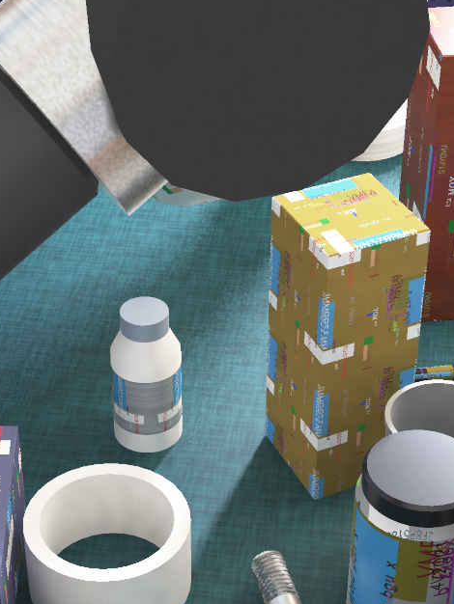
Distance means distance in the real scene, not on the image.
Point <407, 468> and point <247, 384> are 10.3 inches apart.
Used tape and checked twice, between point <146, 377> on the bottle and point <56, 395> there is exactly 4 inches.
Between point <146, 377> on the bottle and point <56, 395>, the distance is 4 inches.
